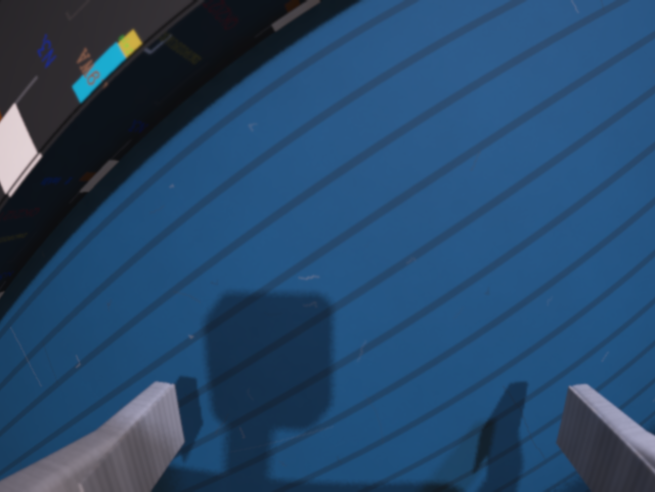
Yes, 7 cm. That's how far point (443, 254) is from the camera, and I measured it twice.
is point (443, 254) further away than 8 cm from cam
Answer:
no
